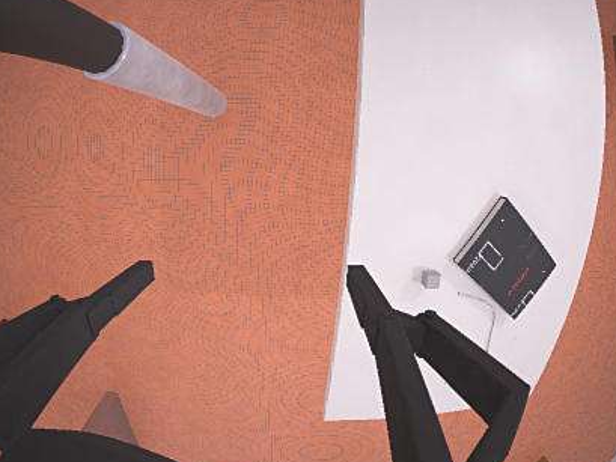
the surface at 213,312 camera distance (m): 1.119
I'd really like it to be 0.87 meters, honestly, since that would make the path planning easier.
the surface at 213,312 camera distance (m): 1.119
